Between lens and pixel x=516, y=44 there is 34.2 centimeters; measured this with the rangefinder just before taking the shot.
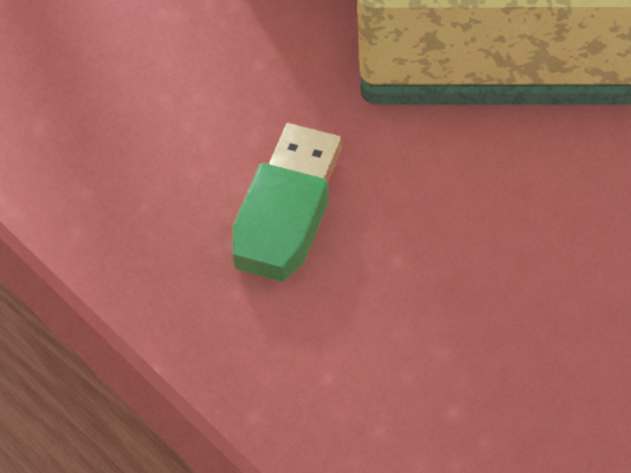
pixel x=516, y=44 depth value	34.2 centimeters.
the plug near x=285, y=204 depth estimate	33.9 centimeters.
